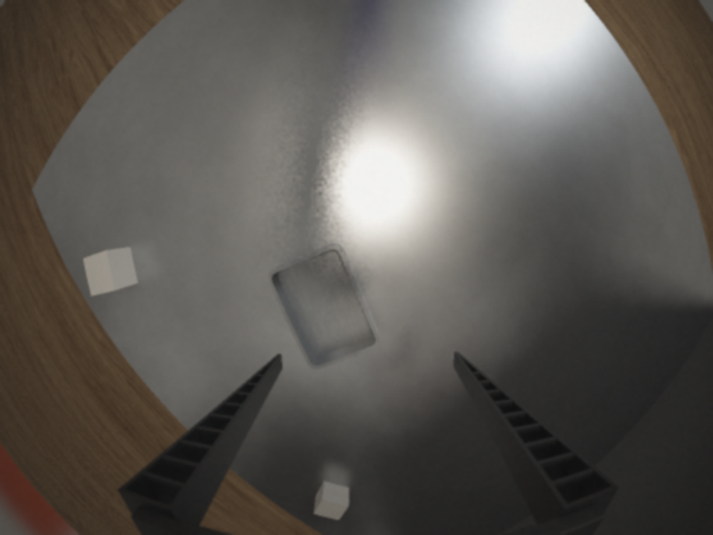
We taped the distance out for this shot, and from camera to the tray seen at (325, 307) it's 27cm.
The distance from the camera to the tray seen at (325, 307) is 27cm.
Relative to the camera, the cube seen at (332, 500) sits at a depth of 27.5cm.
